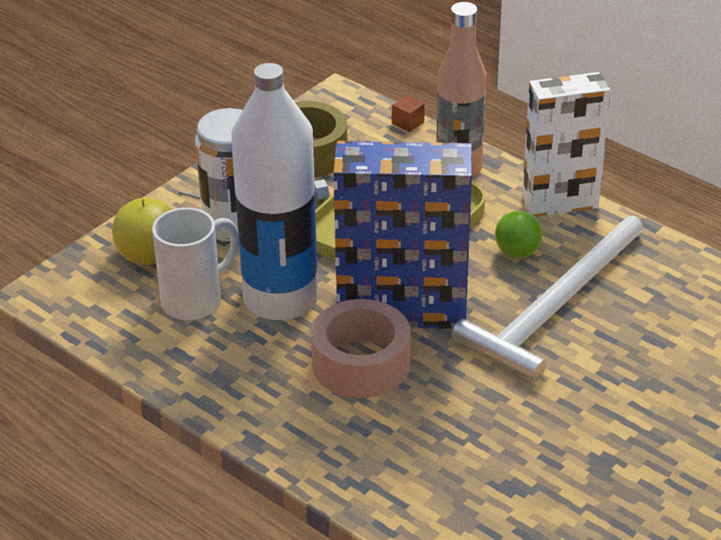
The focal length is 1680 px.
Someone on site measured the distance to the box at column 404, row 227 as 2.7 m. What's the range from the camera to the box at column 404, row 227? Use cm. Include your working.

Distance ≈ 270.0 cm (given)
There's nothing to calculate: the depth is 270.0 cm.
